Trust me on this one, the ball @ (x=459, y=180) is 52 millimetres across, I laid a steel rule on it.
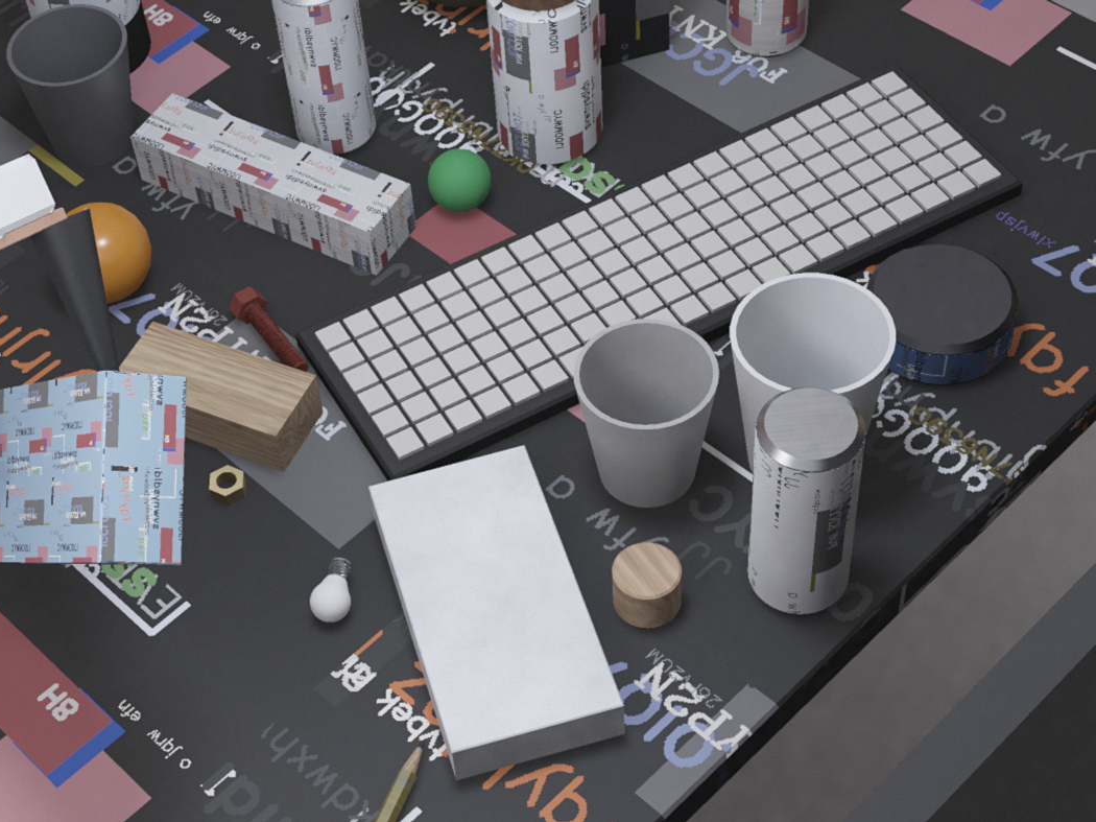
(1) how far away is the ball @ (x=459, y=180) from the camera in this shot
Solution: 1752 millimetres
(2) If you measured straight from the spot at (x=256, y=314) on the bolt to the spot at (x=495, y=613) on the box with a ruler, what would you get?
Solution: 372 millimetres
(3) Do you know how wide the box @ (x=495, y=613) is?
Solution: 125 millimetres
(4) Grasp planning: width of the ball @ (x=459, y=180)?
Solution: 52 millimetres
